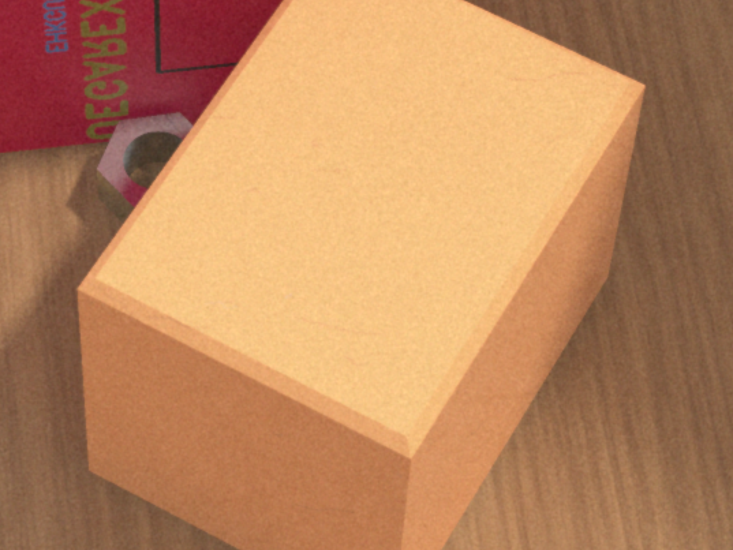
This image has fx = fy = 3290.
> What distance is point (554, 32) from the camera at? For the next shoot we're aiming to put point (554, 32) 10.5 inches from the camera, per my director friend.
16.3 inches
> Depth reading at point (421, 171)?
13.8 inches
